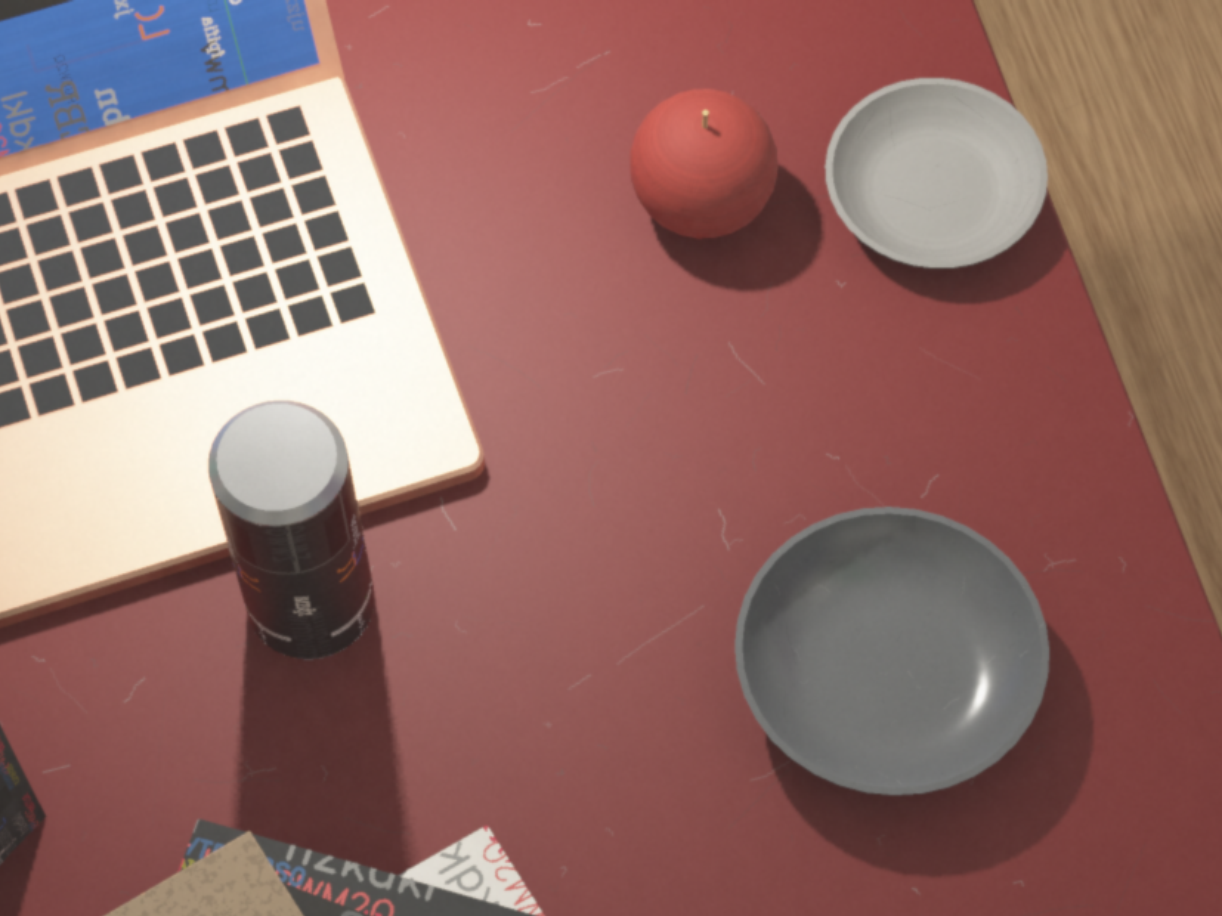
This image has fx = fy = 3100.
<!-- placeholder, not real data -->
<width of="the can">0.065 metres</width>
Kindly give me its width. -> 0.051 metres
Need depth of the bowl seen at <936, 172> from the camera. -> 1.365 metres
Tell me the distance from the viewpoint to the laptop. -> 1.332 metres
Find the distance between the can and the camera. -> 1.16 metres
